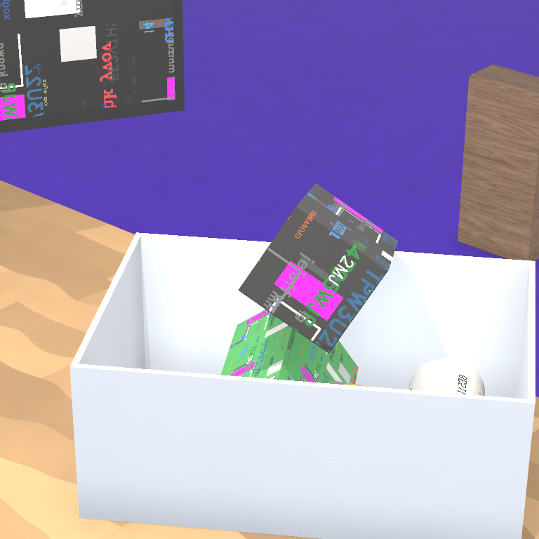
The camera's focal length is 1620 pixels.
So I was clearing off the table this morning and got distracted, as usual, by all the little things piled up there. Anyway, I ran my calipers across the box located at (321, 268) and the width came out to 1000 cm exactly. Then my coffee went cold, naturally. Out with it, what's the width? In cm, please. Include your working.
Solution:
1000 cm can't be right, so I'll go by the picture.
Depth ≈ 106.8 cm
Edge pixels: (276, 236), (366, 299)
Apparent span = √((366 − 276)² + (299 − 236)²) = 110 px
Physical span = depth × apparent span ÷ focal length = 106.8 × 110 ÷ 1620 = 7.3 cm
